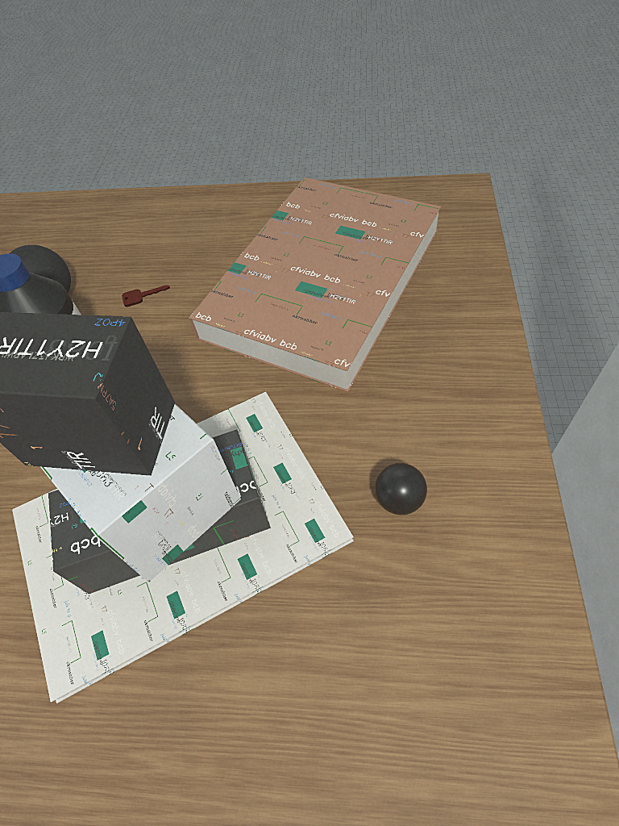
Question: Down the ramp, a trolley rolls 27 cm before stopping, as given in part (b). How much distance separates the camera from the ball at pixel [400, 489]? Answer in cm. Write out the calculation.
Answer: Real span ≈ 3.8 cm
Edge pixels: (375, 489), (426, 489)
Span in pixels = 426 − 375 = 51 px
Focal length ≈ 530 px
Distance from the camera = focal length × real span ÷ span in pixels = 530 × 3.8 ÷ 51 = 39.5 cm
